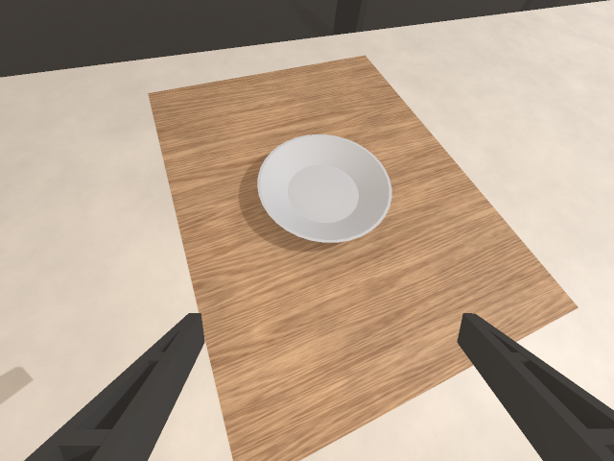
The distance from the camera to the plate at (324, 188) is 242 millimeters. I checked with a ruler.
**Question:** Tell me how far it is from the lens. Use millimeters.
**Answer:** 242 millimeters

